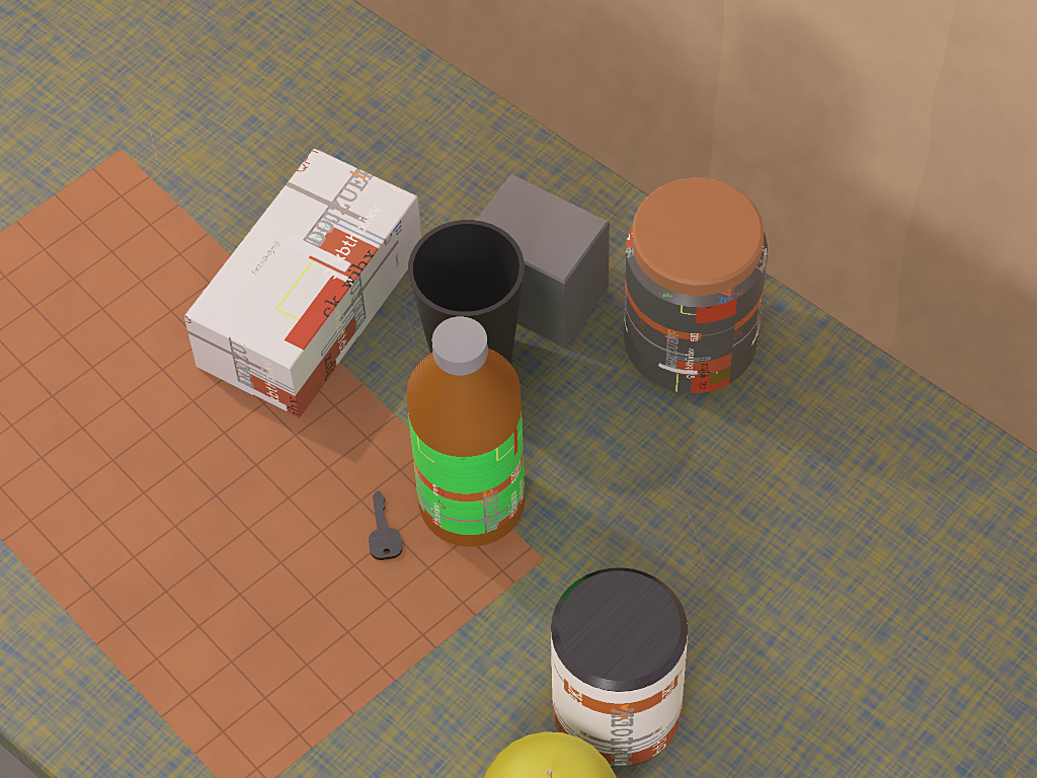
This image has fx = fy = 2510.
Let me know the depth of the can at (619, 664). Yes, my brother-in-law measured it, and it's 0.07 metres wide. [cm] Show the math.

True size = 7.0 cm, as given
Edge pixels: (552, 667), (685, 667)
Size in pixels = 685 - 552 = 133 px
Depth = focal length * true size / size in pixels = 2510 * 7.0 / 133 = 132.1 cm
